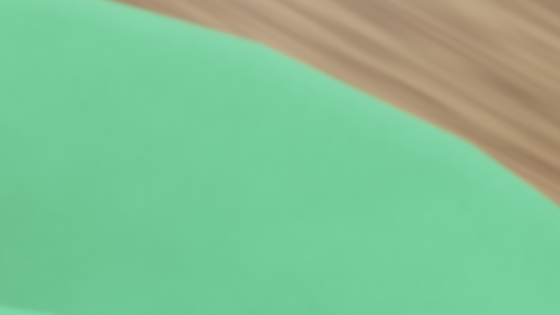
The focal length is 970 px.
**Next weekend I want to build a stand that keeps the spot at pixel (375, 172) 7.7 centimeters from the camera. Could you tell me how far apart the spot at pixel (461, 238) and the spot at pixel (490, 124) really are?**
2.2 centimeters

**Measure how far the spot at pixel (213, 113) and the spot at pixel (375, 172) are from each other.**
1.5 centimeters

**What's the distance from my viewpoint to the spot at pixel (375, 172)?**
8.4 centimeters

